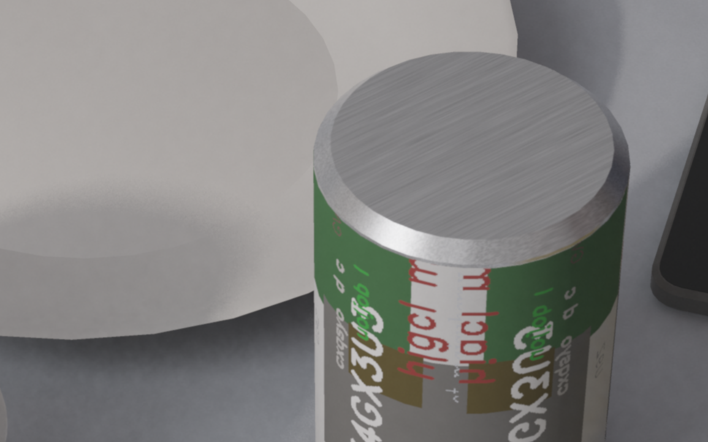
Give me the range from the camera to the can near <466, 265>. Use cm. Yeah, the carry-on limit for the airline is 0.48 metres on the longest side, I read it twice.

About 66.3 centimeters

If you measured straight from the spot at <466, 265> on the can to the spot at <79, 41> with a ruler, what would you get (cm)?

About 24.9 centimeters

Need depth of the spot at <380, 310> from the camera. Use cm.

About 68.2 centimeters

